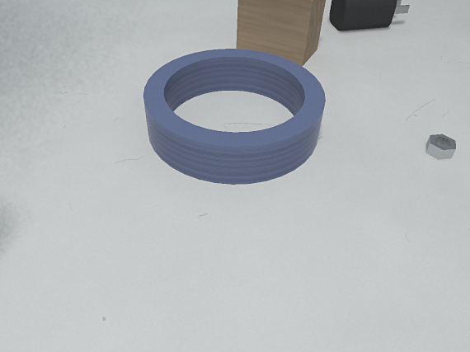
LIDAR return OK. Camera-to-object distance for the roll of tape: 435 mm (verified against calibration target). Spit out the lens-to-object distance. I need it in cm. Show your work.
Distance = 43.5 cm (your figure)
So the depth is 43.5 cm.
